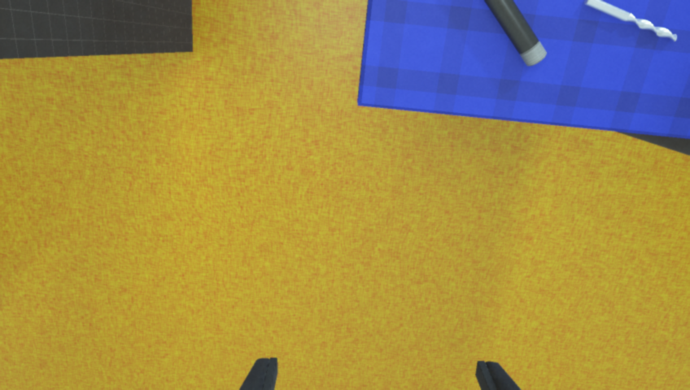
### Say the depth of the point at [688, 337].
About 1.092m.

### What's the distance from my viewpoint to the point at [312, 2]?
0.839m from the camera.

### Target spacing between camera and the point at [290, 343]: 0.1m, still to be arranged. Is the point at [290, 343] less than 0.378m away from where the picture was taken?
no

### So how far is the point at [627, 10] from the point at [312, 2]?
~0.706m

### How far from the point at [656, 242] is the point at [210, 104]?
Somewhere around 1.081m.

